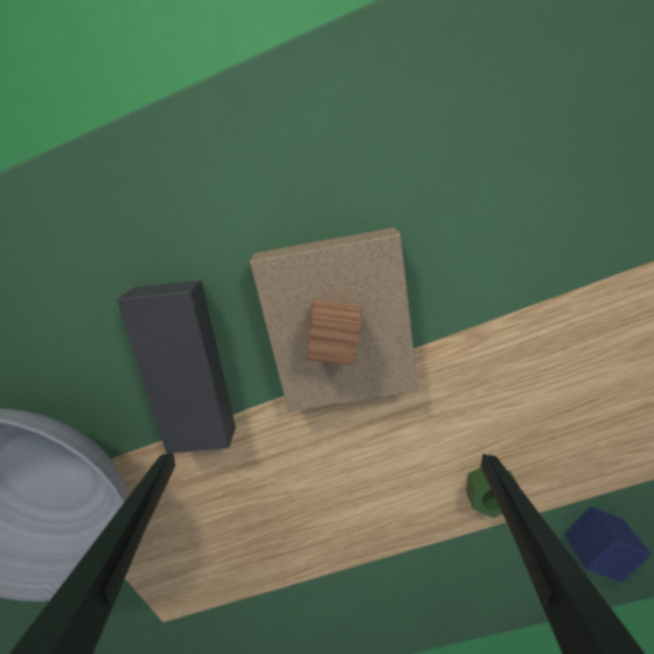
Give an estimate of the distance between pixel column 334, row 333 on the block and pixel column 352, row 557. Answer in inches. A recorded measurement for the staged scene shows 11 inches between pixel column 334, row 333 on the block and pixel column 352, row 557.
It comes to 11 inches.
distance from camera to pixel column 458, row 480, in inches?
Depth: 15.3 inches.
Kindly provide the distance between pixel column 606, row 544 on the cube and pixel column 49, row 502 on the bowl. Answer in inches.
It comes to 19.8 inches.
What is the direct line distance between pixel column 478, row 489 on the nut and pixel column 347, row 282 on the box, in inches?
I get 8.7 inches.
